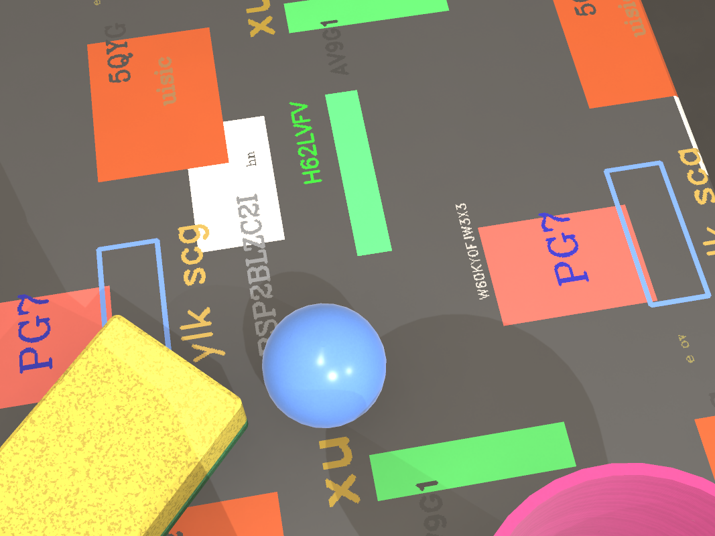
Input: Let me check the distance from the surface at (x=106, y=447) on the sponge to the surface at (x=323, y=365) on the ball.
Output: Approximately 76 millimeters.
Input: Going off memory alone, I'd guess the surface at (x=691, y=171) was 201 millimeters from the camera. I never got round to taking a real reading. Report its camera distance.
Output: Approximately 393 millimeters.
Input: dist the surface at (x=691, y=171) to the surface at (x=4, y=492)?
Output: Approximately 285 millimeters.
